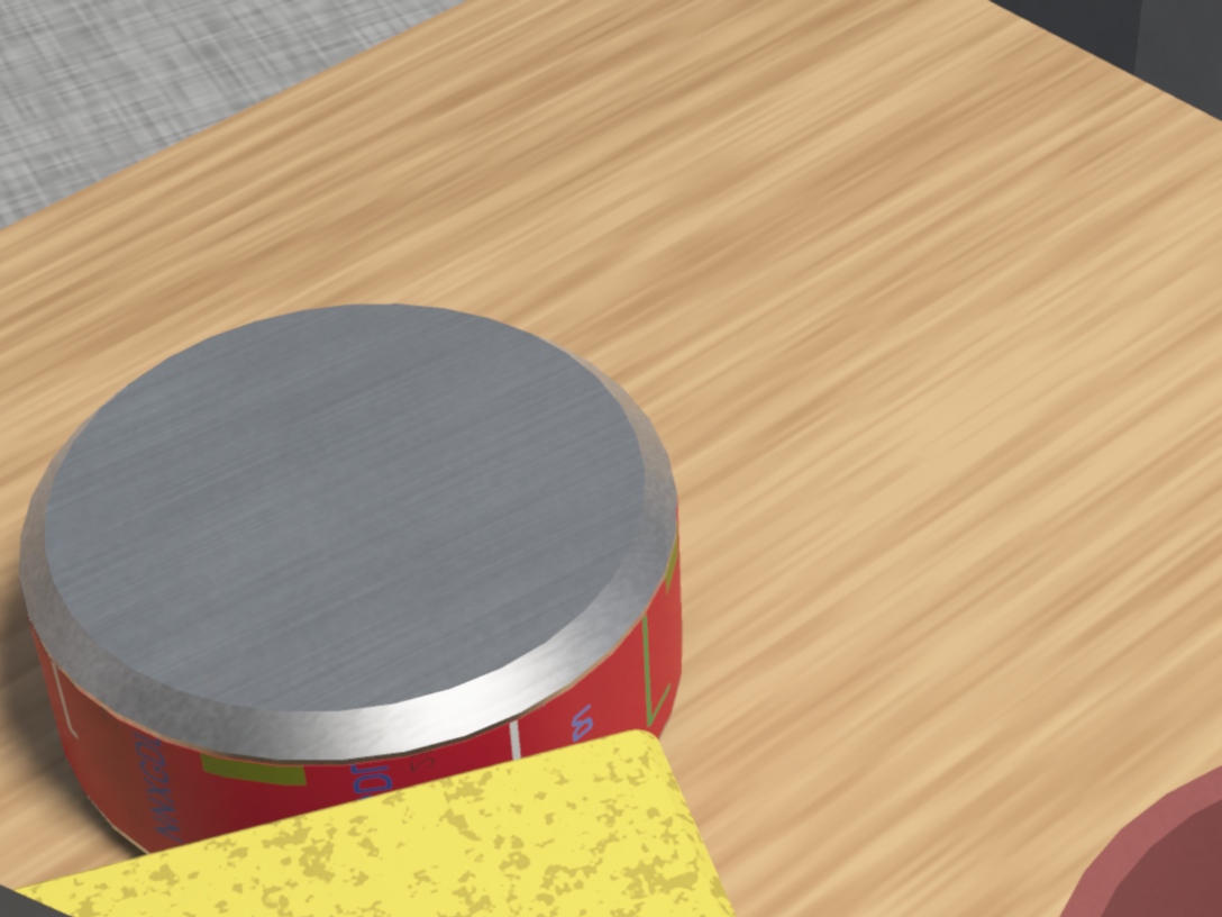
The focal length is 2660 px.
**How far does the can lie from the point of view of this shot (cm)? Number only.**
33

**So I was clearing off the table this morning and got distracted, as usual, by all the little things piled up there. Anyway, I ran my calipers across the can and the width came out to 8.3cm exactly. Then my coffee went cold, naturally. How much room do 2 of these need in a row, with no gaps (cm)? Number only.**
16.6

